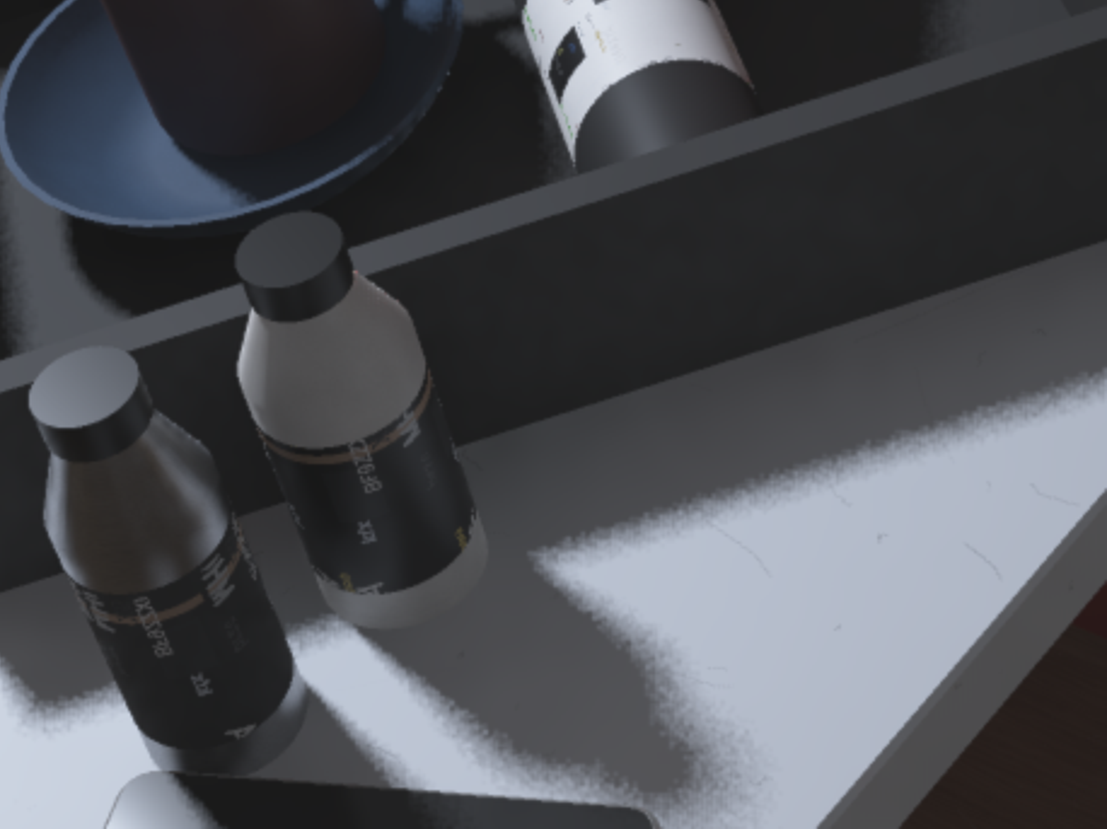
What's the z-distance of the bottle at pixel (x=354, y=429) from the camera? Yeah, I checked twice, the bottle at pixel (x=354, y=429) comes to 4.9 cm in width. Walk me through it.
Real size = 4.9 cm, as given
Edges: (267, 449), (432, 389)
Size in pixels = sqrt((432 - 267)^2 + (449 - 389)^2) = 176 px
Focal length: about 3510 px
Depth = focal length * real size / size in pixels = 3510 * 4.9 / 176 = 97.7 cm
